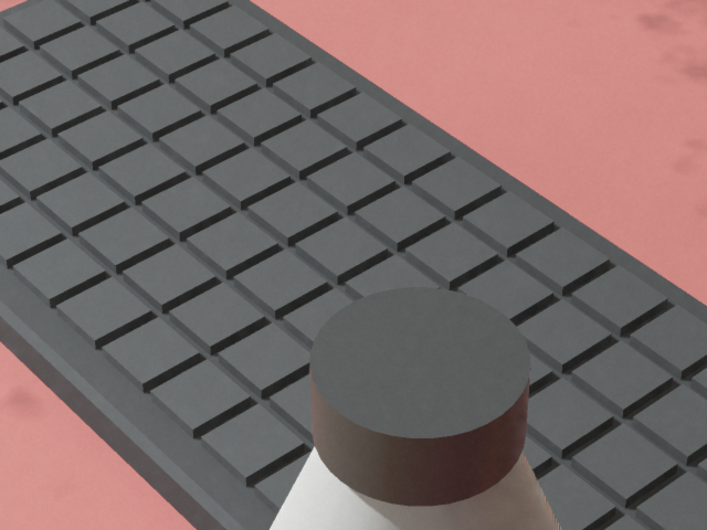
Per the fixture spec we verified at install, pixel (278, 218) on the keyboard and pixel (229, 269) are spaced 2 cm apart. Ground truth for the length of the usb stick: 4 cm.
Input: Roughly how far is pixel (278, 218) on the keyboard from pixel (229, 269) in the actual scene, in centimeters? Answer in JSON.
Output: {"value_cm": 2}
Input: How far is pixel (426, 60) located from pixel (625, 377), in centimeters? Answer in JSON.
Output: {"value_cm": 14}
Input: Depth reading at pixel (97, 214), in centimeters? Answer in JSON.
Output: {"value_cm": 42.5}
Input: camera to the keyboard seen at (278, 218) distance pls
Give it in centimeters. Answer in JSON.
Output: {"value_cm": 42.4}
